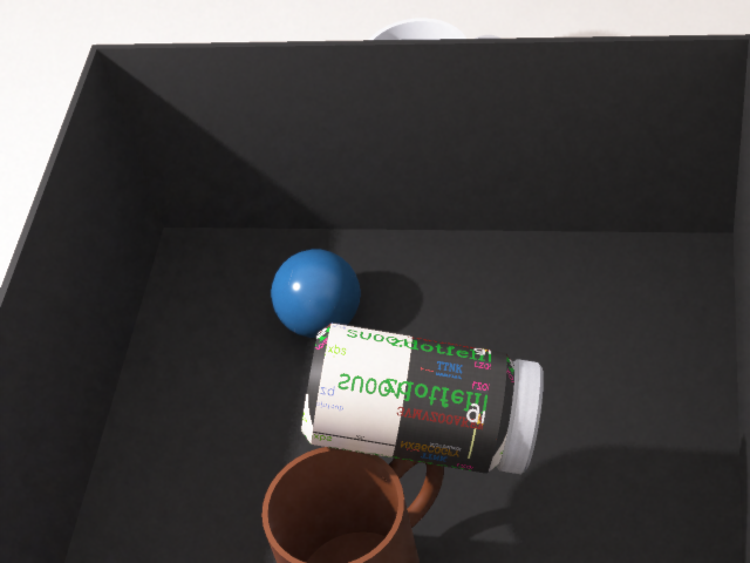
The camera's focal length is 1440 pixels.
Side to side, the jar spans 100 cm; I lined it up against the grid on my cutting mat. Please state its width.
It looks closer to 6.3 cm, so I'd double-check that 100 cm.
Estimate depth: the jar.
72.7 cm.
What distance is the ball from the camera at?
89.4 cm.
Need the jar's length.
11.8 cm.
